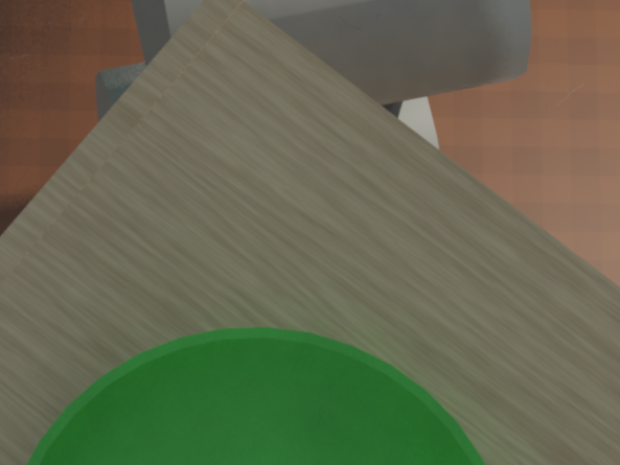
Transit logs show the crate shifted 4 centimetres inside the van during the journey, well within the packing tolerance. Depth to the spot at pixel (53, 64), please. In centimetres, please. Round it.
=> 166
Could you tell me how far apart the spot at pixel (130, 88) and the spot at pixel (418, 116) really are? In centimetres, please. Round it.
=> 38
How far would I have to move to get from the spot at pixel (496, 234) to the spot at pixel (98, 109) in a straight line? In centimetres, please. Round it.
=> 46
